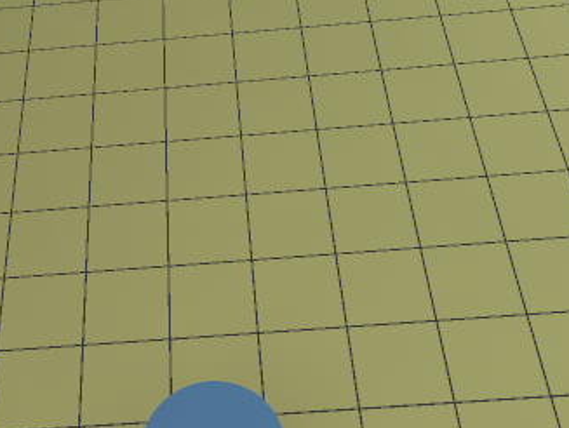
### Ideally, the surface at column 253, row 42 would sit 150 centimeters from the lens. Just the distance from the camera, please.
33.9 centimeters

